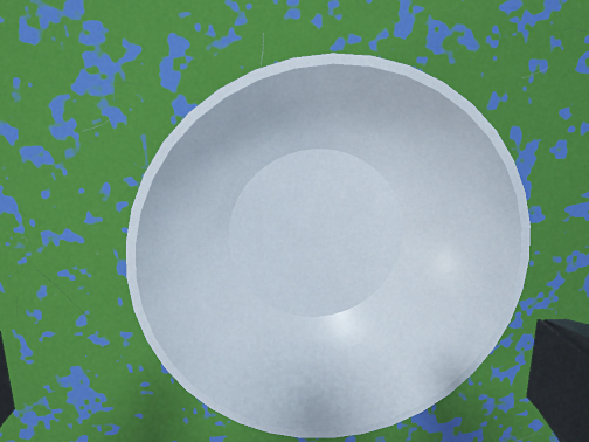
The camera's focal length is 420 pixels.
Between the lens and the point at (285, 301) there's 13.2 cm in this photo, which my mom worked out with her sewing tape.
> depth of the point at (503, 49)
12.1 cm
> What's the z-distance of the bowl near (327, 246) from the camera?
12.9 cm
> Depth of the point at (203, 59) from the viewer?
11.4 cm
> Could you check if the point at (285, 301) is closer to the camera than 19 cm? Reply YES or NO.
YES
